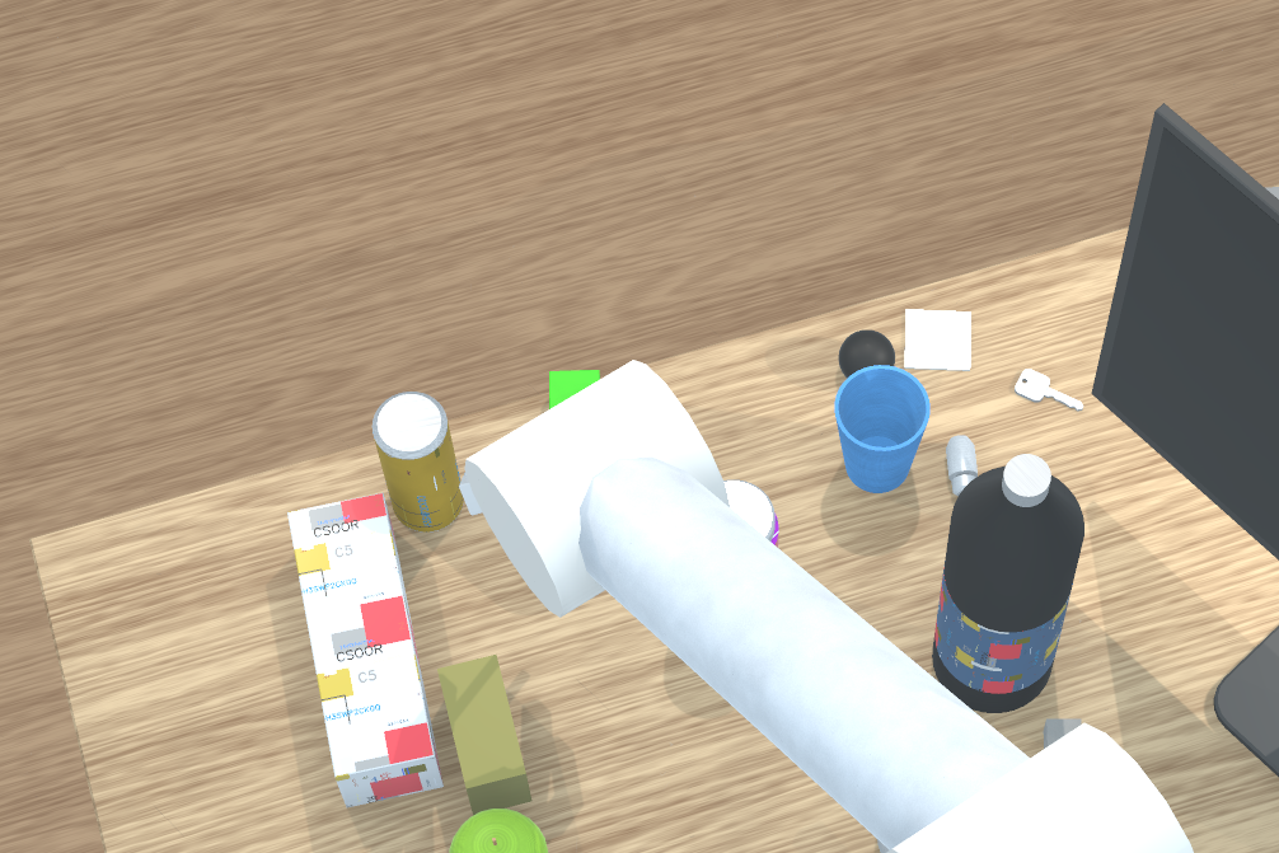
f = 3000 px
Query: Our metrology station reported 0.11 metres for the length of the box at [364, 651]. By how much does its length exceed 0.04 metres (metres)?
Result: 0.07 metres
